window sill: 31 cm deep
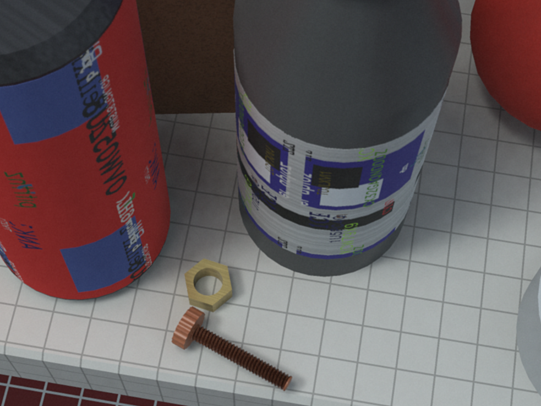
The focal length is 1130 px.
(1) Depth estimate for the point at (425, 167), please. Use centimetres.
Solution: 35.4
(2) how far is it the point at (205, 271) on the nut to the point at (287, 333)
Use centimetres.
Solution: 3
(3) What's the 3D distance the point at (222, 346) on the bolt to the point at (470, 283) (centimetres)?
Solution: 7.7
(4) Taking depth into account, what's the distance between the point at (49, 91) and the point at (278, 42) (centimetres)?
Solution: 5
